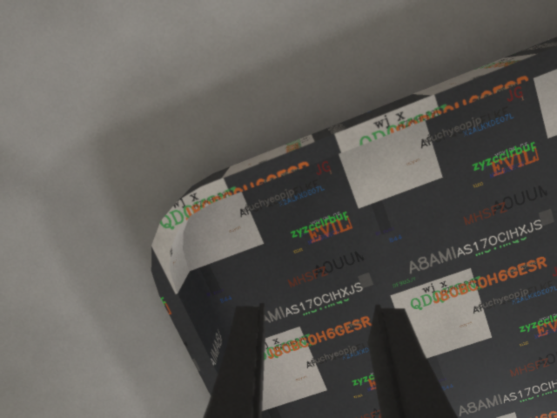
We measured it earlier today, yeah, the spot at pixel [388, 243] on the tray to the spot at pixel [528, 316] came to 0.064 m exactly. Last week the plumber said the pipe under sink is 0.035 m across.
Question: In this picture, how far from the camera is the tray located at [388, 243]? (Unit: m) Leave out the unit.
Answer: 0.166

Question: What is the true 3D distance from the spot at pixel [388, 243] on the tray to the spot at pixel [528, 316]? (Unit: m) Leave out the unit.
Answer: 0.064

